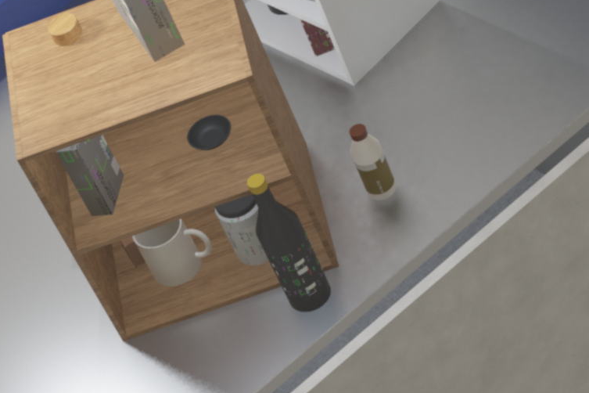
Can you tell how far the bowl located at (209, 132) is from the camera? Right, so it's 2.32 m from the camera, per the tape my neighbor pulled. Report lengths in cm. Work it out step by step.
Distance from the camera = 232.0 cm (your figure)
Answer: 232.0 cm
